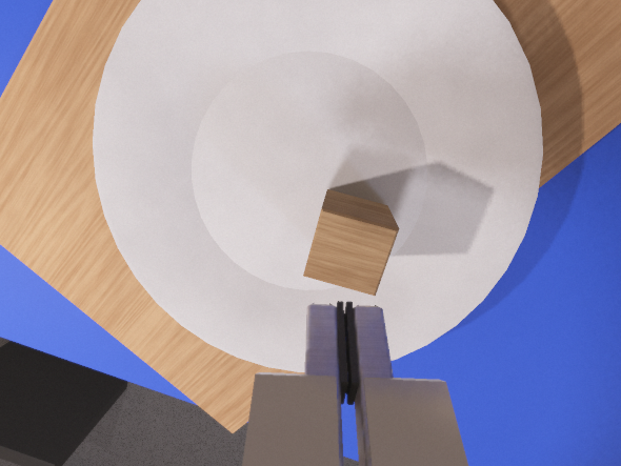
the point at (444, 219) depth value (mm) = 194
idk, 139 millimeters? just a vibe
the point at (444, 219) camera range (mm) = 194
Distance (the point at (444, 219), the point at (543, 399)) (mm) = 142
